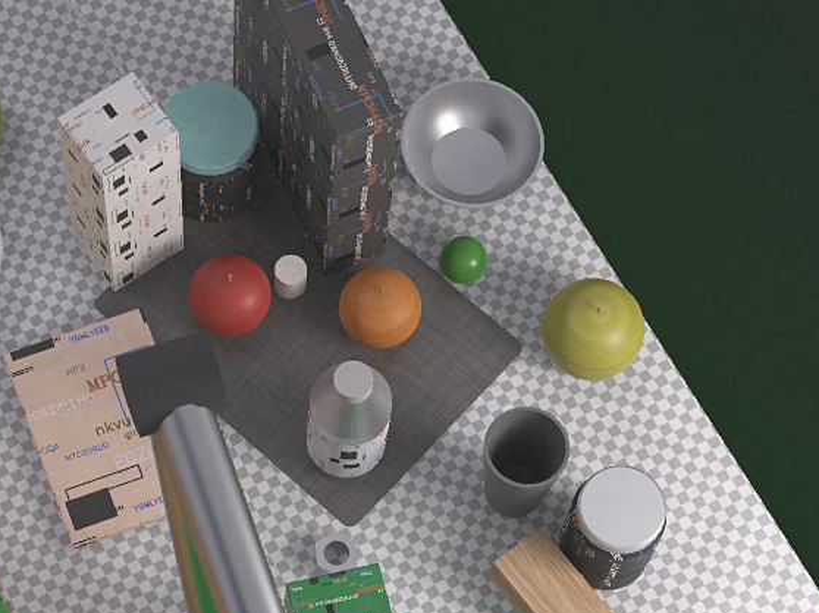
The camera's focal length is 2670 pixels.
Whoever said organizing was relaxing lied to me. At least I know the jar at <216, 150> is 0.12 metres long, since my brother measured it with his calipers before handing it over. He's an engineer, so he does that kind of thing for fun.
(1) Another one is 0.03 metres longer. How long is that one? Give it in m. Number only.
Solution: 0.15
